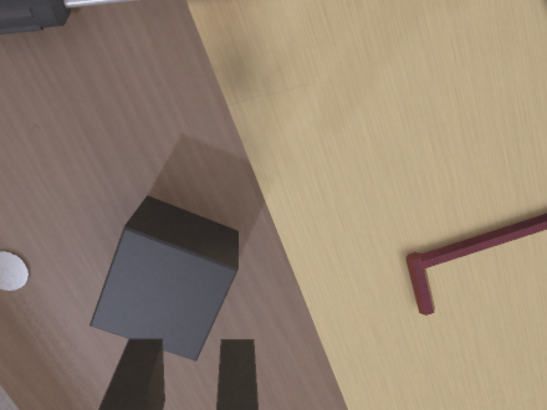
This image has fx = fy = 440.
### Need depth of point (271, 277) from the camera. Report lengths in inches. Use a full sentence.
The depth of point (271, 277) is 7.9 inches.

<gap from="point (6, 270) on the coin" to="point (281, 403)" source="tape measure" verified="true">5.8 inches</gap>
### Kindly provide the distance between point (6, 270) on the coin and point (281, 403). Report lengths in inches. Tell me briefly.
Straight-line distance, point (6, 270) on the coin to point (281, 403): 5.8 inches.

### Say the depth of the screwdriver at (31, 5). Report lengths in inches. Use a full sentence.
In camera coordinates, the screwdriver at (31, 5) has a depth of 5.8 inches.

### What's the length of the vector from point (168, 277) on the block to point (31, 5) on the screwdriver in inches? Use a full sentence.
The direct distance between point (168, 277) on the block and point (31, 5) on the screwdriver works out to 4 inches.

